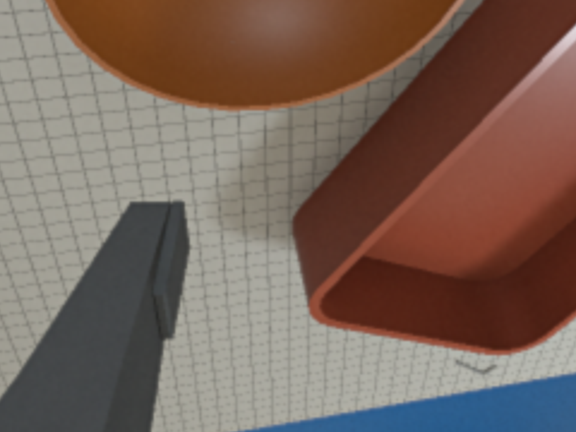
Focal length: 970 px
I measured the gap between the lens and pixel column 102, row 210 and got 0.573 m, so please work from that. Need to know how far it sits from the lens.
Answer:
From what you told me, 0.573 m.
